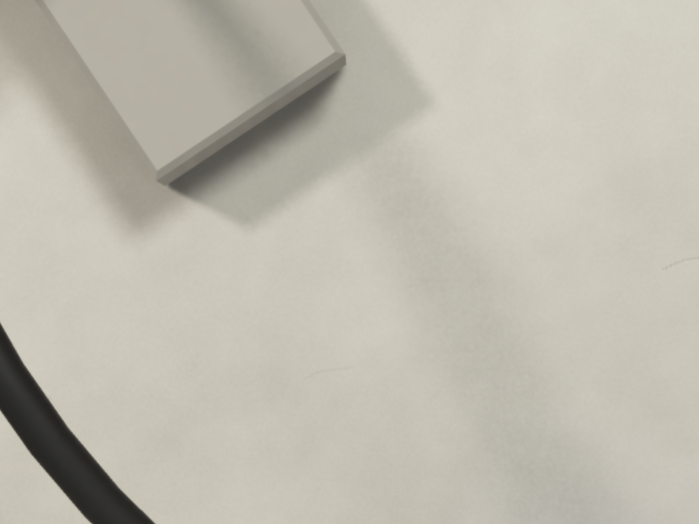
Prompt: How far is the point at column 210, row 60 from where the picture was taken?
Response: 0.763 metres

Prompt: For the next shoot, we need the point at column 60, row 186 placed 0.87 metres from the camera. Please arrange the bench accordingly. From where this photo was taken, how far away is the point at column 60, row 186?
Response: 0.803 metres

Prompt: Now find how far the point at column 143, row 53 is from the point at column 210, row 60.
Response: 0.019 metres

